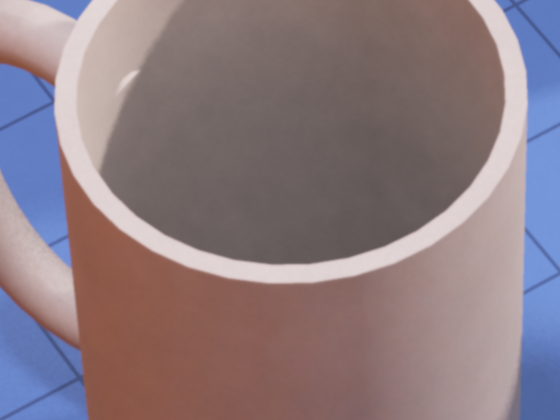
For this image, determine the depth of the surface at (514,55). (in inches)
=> 25.3
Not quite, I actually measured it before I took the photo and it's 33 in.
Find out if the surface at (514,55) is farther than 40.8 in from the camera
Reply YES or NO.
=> NO
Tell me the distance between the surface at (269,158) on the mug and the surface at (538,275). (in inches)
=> 3.9
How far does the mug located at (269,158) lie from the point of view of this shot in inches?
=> 36
